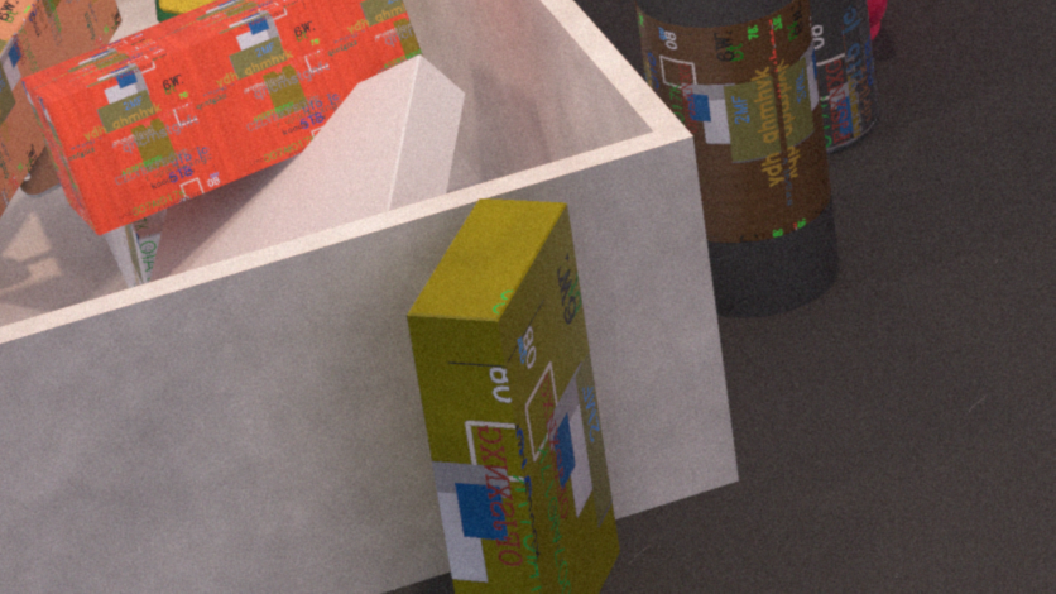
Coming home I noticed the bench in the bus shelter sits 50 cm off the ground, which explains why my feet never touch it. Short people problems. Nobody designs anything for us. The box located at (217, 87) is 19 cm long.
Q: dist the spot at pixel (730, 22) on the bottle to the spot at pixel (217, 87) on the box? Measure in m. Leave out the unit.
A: 0.25
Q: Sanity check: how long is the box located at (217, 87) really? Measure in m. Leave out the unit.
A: 0.19
